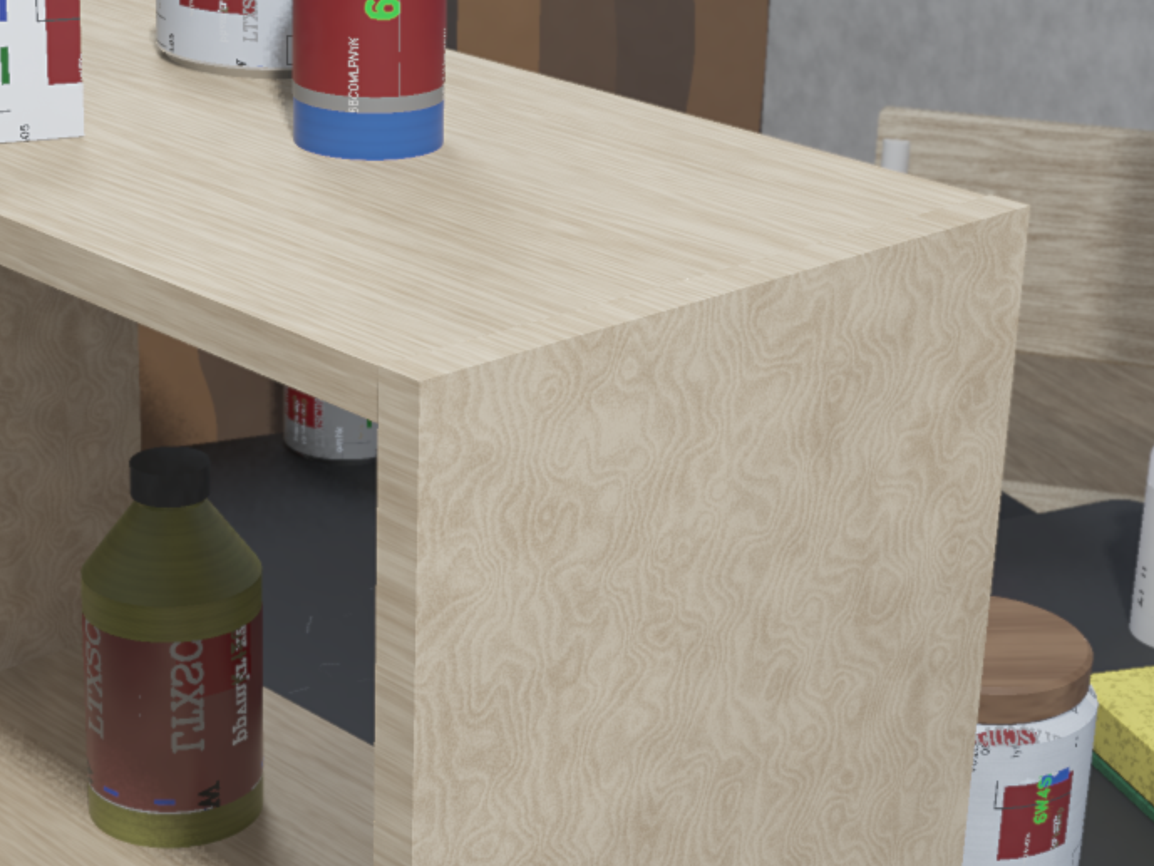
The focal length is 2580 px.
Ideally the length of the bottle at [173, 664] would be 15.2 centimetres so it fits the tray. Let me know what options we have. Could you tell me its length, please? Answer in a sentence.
I make the bottle at [173, 664] about 15.4 centimetres.
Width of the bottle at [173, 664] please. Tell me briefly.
Looks like 6.7 centimetres.
